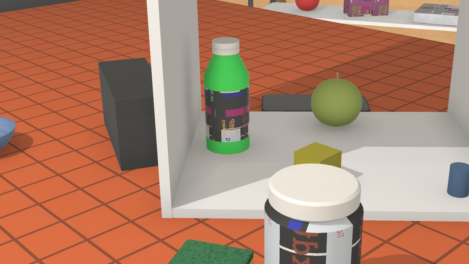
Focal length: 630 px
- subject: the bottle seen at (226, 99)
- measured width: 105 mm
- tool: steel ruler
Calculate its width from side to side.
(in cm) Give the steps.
Real size ≈ 10.5 cm, as given
There's nothing to calculate: the width is 10.5 cm.
